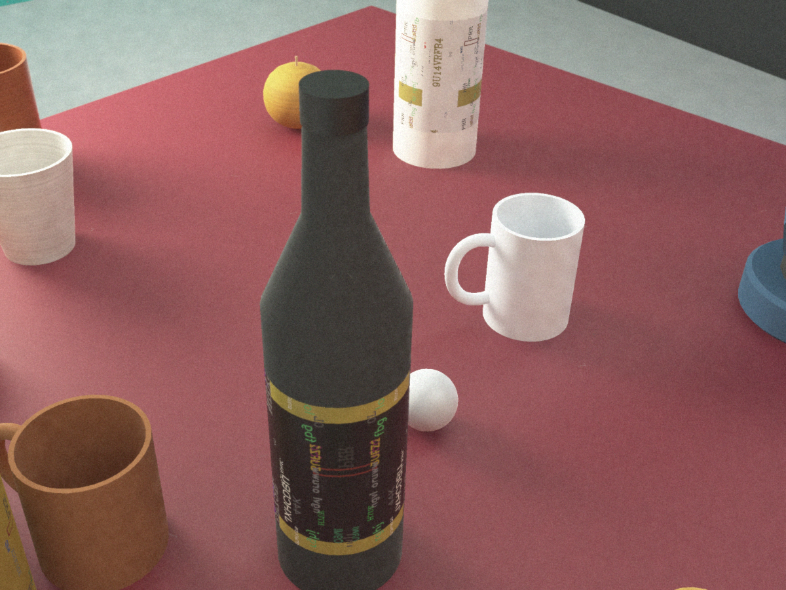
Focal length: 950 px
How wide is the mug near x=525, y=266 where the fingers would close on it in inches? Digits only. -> 3.9
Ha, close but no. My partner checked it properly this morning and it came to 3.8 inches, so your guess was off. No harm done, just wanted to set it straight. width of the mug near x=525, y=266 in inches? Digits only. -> 3.8
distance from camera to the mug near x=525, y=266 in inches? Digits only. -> 27.4
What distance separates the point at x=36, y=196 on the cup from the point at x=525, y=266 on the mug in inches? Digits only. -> 15.5
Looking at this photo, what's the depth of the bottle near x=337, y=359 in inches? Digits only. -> 17.2
